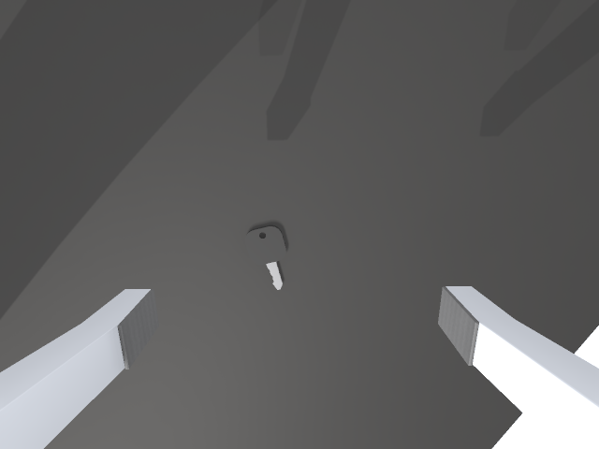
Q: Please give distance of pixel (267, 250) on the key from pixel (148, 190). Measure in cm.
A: Approximately 7.6 cm.
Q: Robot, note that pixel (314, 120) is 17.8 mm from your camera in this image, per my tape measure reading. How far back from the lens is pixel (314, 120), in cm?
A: That 17.8 mm doesn't fit this picture. I'd estimate 17.8 cm.
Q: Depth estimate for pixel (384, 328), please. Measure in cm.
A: I'd estimate 21.6 cm.
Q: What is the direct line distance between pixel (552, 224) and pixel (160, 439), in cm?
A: Close to 30.1 cm.
